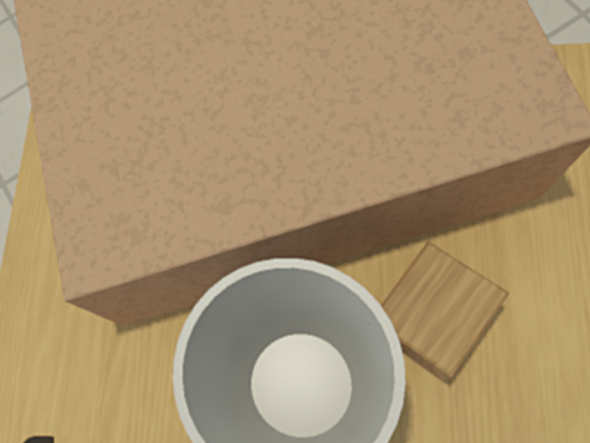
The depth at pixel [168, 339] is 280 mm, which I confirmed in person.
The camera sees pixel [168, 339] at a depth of 280 mm.
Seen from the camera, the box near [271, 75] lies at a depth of 244 mm.
